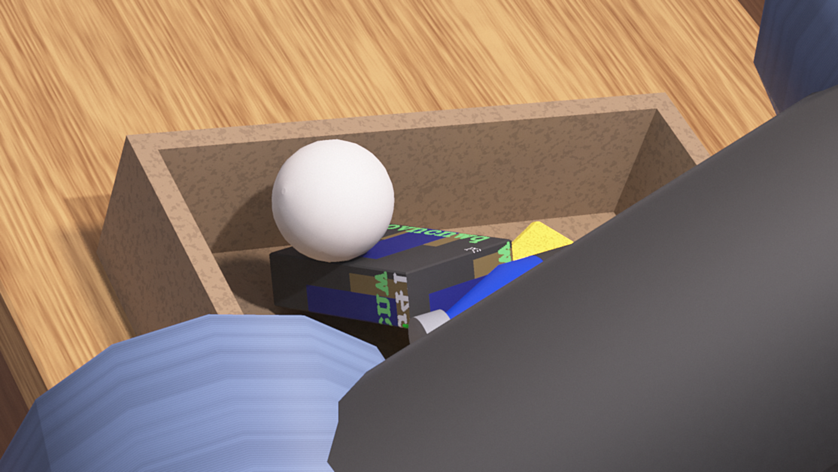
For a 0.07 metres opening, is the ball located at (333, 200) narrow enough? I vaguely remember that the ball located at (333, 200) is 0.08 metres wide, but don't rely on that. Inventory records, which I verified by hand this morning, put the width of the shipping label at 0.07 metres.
yes
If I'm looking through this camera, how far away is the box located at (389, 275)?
approx. 1.22 metres
